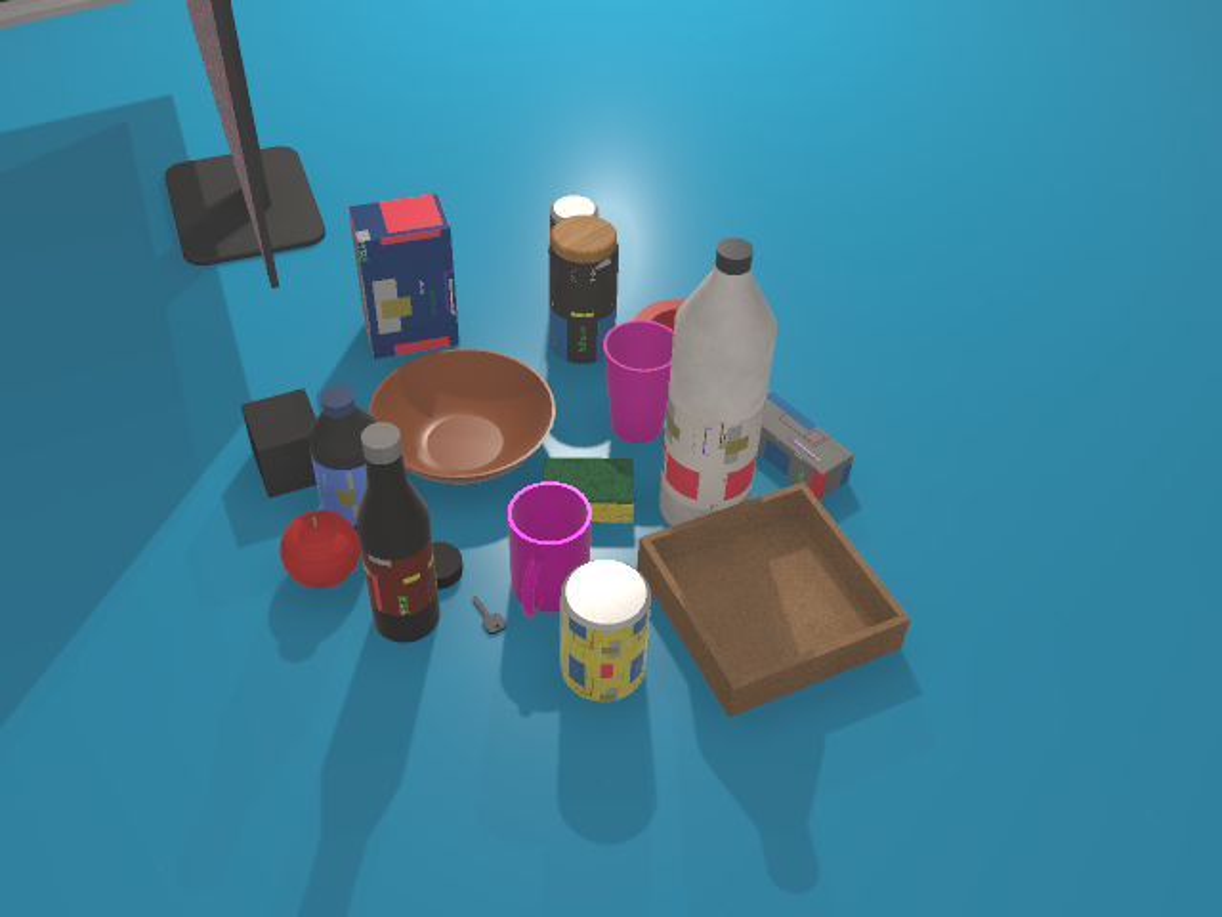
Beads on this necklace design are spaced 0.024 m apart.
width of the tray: 0.185 m
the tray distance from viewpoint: 1.157 m
